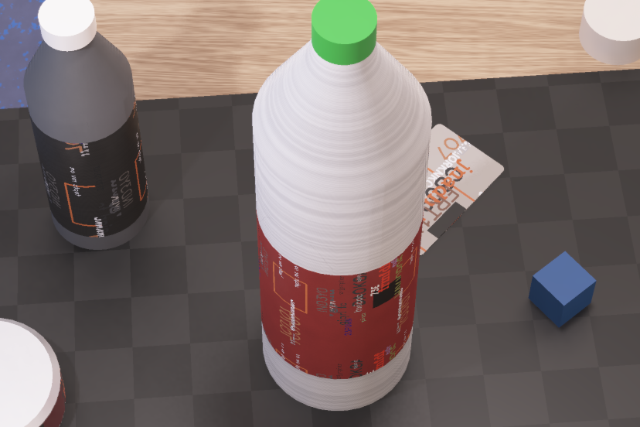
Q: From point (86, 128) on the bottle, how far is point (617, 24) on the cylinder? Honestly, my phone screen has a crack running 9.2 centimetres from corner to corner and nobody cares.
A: Around 37.2 centimetres
